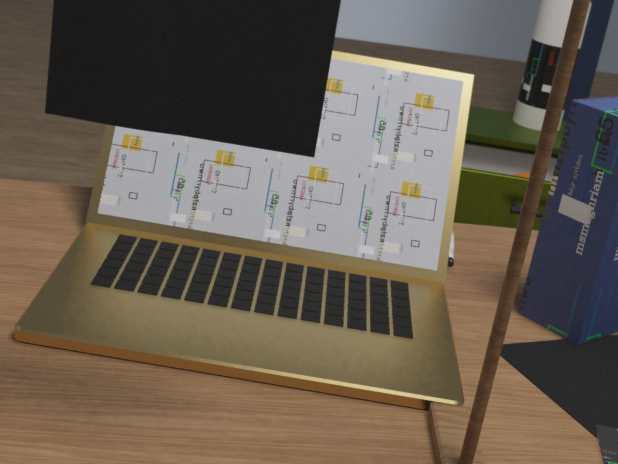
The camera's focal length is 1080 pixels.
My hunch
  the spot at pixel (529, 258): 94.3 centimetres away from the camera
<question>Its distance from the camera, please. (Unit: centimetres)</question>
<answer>~112.2 centimetres</answer>
